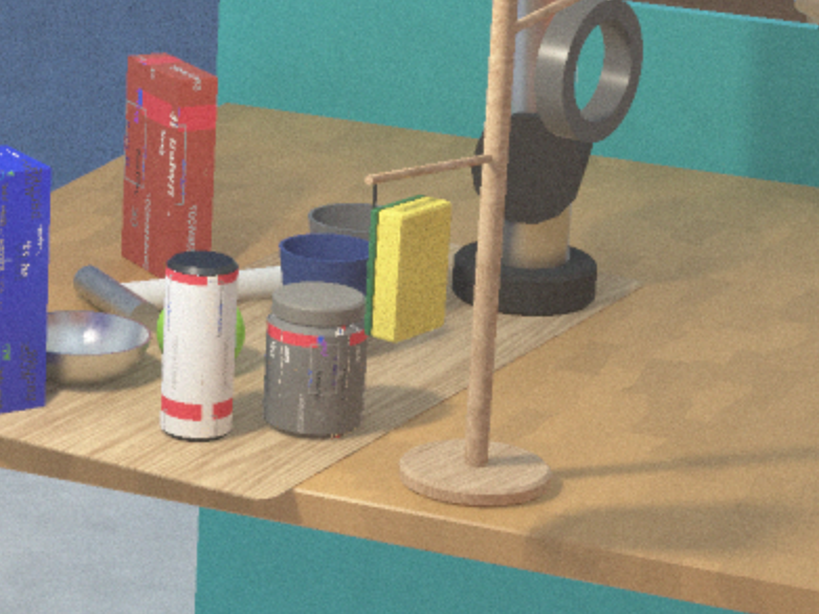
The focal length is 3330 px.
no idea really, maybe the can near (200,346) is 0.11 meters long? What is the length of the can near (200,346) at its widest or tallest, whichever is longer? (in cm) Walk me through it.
Distance from the camera ≈ 244.2 cm
Edges: (195, 441), (203, 253)
Size in the image = √((203 − 195)² + (441 − 253)²) = 188 px
True size = distance from the camera × size in the image ÷ focal length = 244.2 × 188 ÷ 3330 = 13.8 cm
